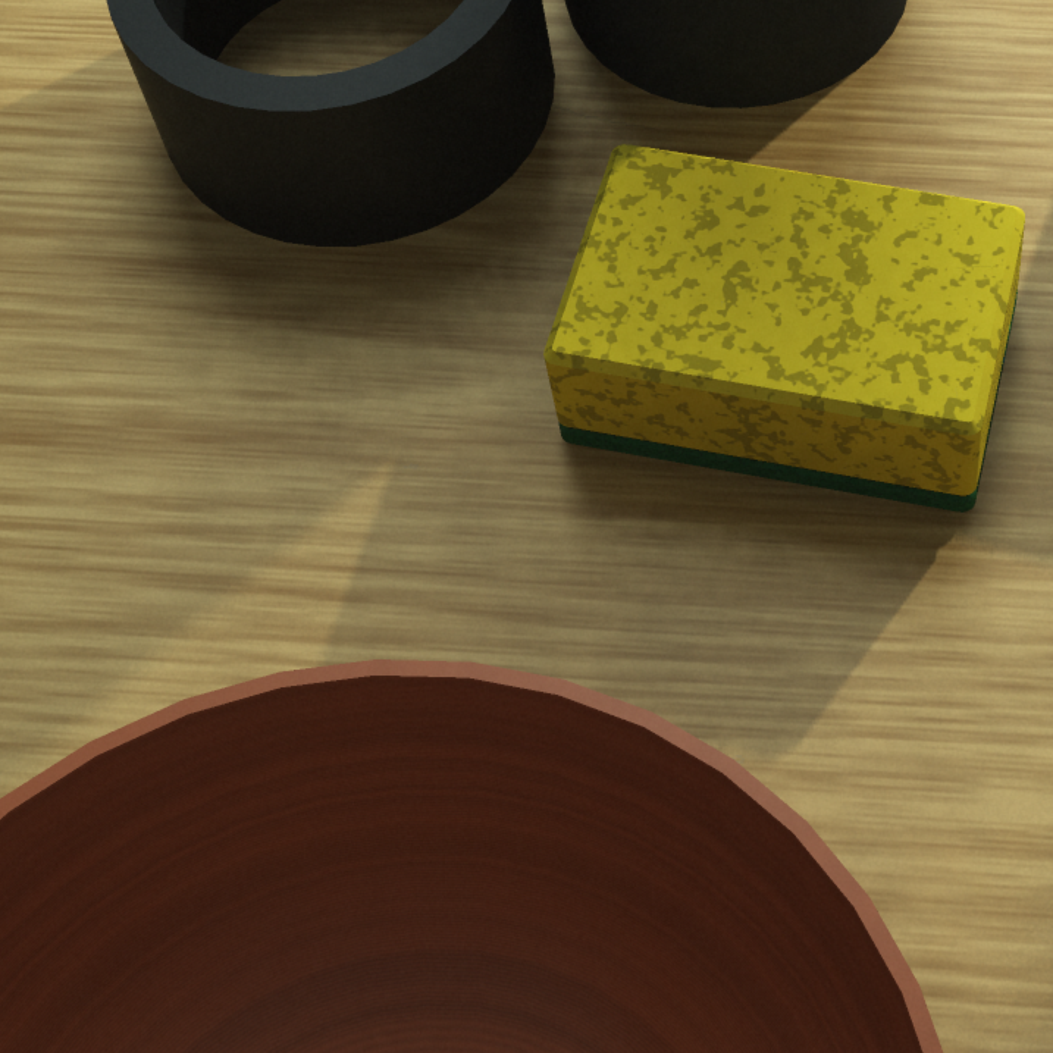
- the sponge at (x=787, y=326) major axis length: 3.7 inches.
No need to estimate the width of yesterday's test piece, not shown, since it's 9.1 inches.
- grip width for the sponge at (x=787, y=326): 2.6 inches.
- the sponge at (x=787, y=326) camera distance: 17.8 inches.
